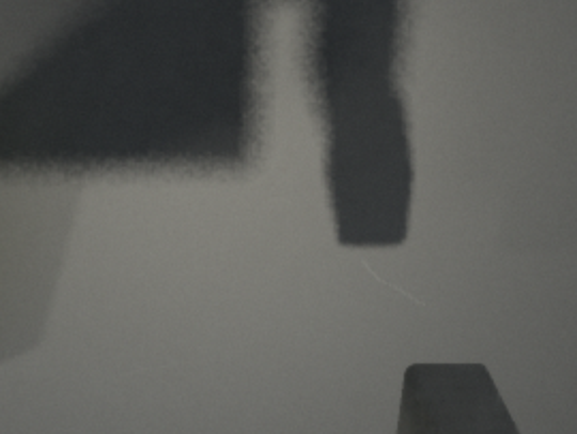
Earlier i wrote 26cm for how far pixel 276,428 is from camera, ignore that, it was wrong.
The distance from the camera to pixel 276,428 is 16.8cm.
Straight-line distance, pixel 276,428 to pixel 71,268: 4.4cm.
